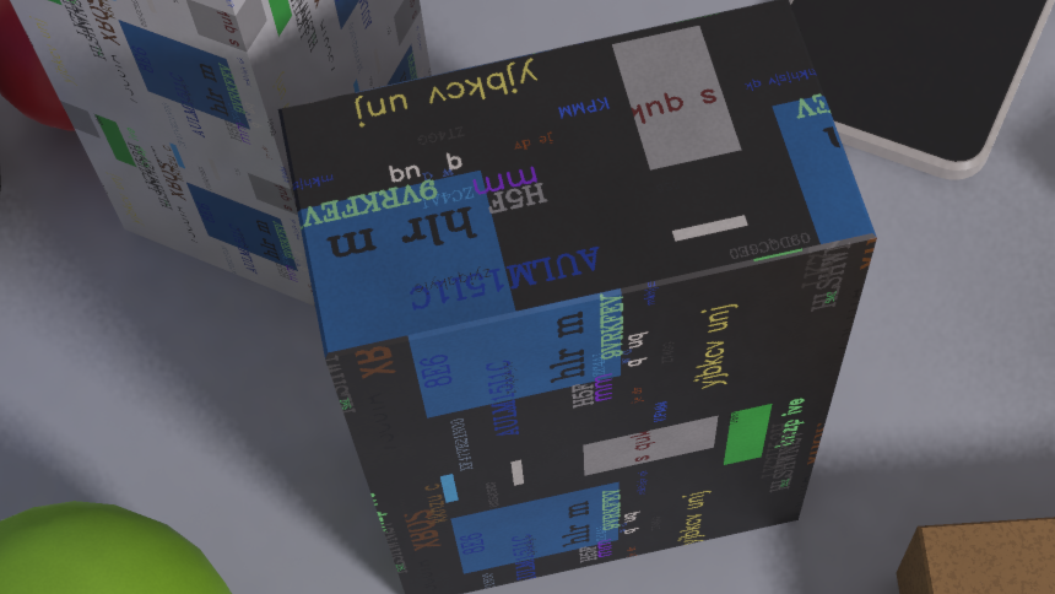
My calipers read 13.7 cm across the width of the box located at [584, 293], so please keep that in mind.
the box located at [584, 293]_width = 13.7 cm
